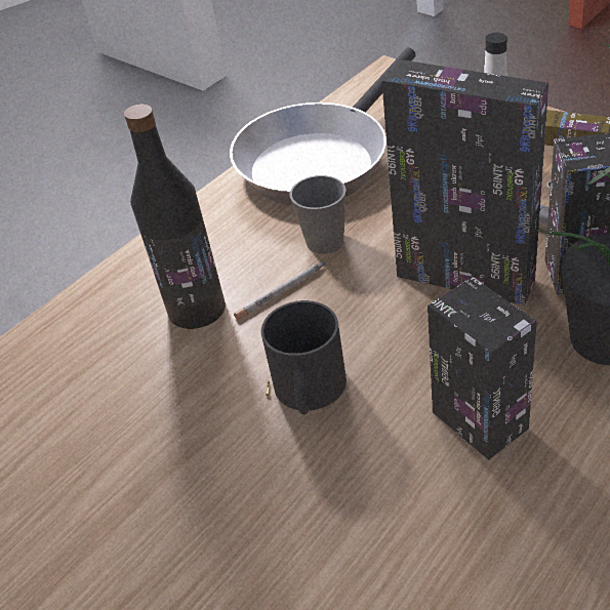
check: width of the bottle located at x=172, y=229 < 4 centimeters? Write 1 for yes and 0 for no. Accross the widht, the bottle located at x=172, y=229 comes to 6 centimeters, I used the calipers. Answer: 0.
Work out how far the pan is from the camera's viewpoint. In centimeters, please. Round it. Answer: 120 centimeters.
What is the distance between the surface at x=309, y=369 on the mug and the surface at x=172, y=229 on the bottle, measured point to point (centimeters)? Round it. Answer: 19 centimeters.
